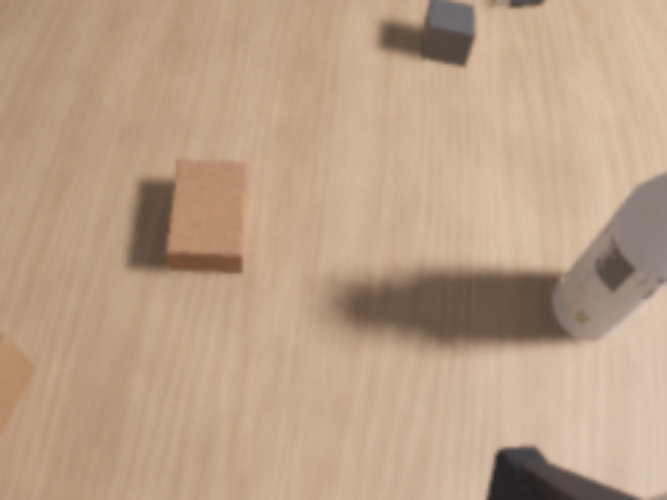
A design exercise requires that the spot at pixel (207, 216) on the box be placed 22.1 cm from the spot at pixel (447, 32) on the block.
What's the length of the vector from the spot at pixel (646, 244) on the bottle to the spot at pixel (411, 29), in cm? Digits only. 26.2
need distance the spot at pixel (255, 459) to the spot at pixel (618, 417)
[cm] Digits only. 20.5
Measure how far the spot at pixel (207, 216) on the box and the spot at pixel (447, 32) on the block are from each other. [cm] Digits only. 21.2
